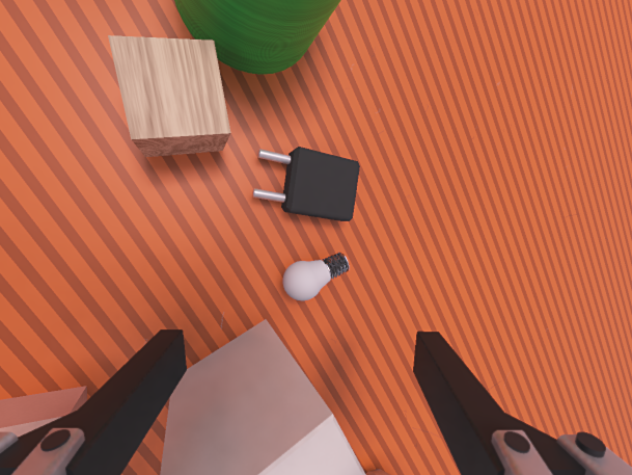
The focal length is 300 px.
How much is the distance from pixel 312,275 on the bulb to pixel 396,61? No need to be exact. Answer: 0.14 metres
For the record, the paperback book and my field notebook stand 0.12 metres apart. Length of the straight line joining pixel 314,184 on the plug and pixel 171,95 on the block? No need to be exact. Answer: 0.07 metres
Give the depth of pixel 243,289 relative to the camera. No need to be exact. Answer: 0.15 metres
